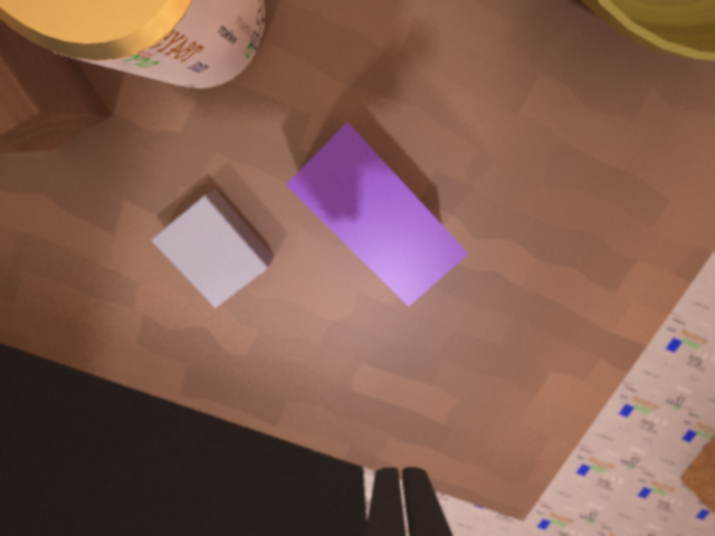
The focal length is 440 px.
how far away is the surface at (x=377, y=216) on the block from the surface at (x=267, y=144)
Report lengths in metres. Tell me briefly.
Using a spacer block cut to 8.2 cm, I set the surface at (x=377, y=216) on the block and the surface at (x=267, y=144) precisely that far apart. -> 0.082 meters
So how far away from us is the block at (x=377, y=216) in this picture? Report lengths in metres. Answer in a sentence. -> It's 0.191 meters away.
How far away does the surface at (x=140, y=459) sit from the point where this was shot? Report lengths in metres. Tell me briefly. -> Depth: 0.545 meters.
